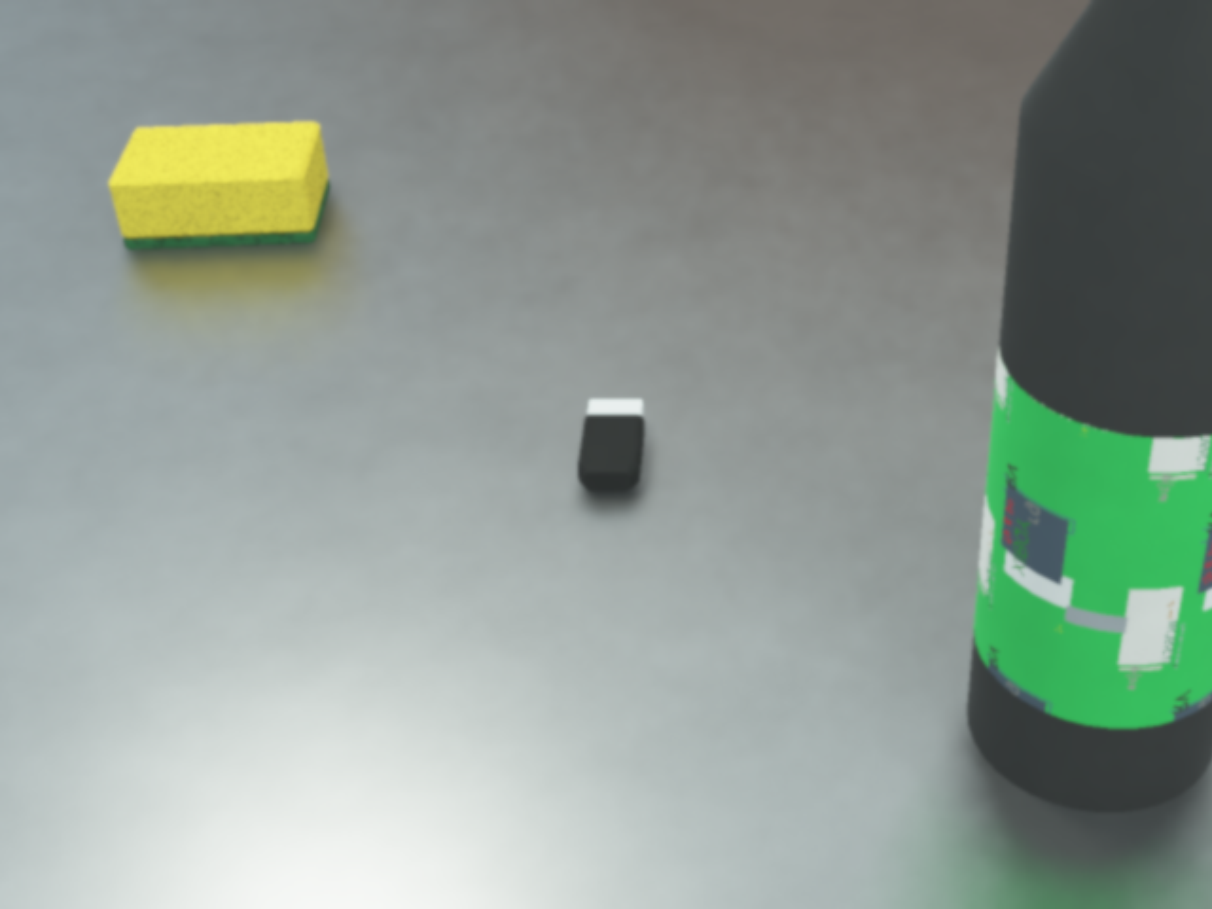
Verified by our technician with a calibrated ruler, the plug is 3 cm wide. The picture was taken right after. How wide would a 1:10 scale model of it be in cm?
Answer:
0.3 cm
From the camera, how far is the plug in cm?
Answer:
85.9 cm
